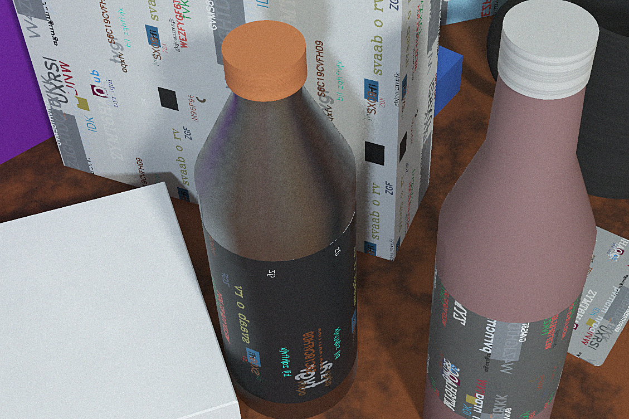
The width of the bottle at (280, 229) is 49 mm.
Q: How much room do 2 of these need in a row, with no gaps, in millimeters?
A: 98 mm
